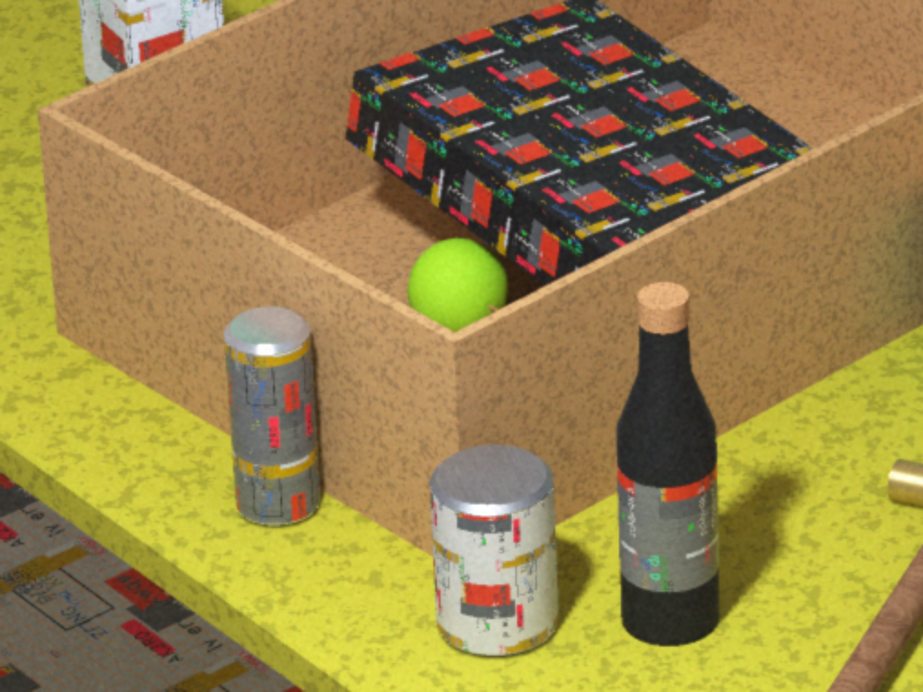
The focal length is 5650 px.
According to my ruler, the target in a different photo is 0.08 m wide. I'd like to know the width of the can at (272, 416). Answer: Approx. 0.05 m.
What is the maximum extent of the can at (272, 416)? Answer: Approx. 0.14 m.
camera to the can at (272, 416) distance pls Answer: Approx. 3.48 m.
